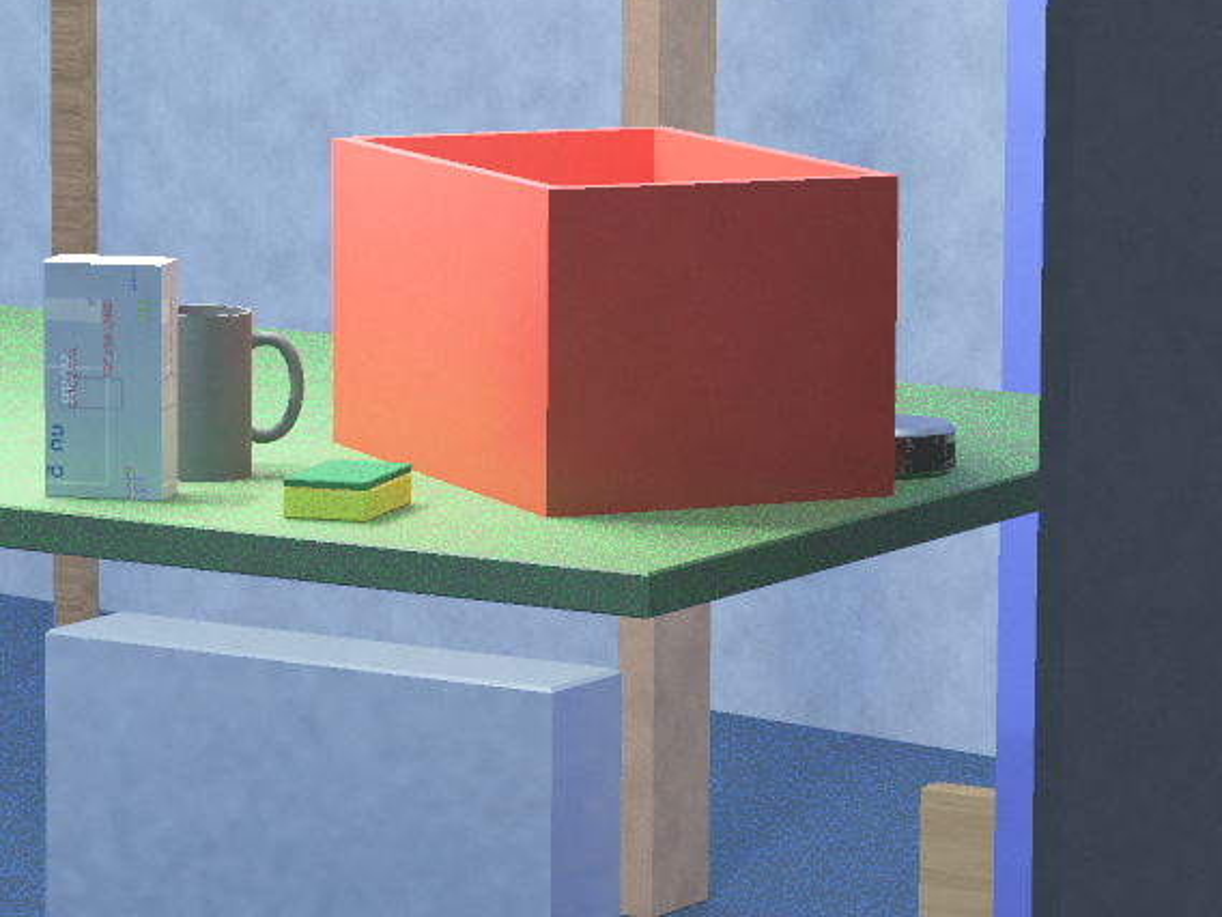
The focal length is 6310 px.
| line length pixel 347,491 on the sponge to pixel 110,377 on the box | 0.2 meters |
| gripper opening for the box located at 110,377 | 0.09 meters |
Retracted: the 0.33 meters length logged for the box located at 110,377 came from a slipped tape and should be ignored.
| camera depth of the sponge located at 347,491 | 4.17 meters |
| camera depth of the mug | 4.34 meters |
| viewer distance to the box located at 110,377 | 4.25 meters |
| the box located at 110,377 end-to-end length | 0.16 meters |
